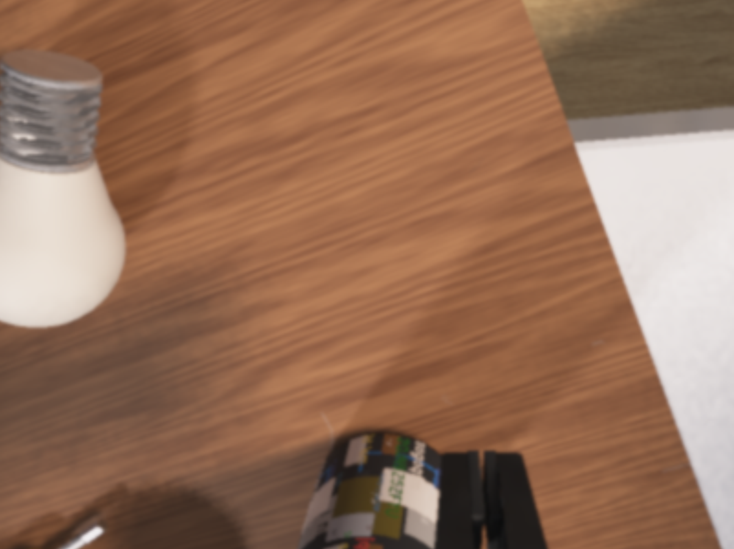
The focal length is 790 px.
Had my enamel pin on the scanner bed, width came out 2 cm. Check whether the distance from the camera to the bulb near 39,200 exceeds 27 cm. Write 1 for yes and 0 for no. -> 0
